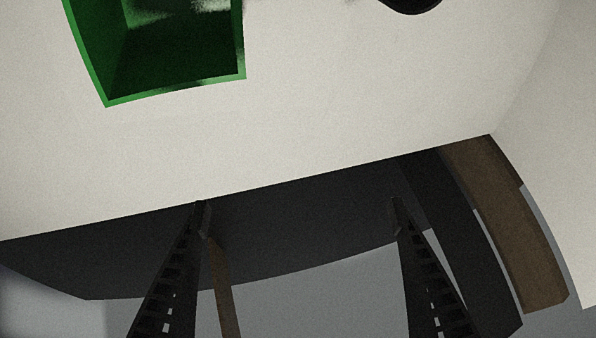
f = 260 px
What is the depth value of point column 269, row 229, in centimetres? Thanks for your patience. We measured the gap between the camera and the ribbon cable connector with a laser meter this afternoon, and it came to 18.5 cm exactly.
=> About 253.6 cm.
